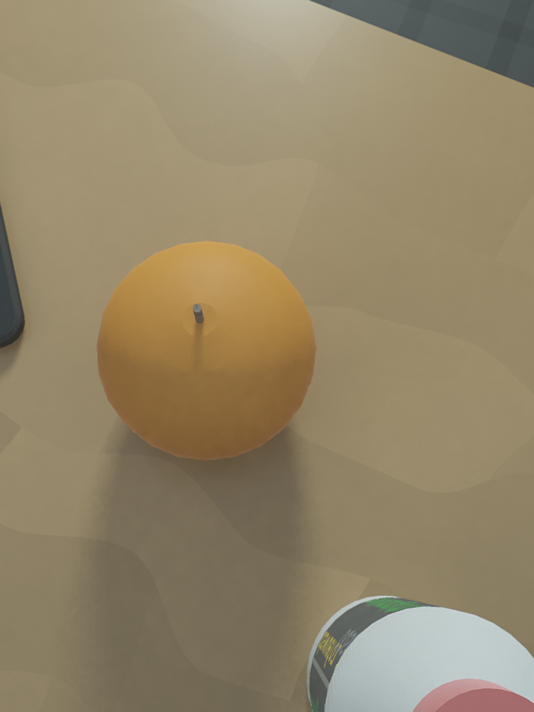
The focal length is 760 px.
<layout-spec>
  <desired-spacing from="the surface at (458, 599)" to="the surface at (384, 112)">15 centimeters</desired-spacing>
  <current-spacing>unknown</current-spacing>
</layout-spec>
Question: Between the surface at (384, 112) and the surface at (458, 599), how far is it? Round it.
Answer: 19 centimeters

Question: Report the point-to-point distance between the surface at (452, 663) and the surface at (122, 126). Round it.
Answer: 24 centimeters

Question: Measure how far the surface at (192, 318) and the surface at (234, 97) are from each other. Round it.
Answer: 14 centimeters

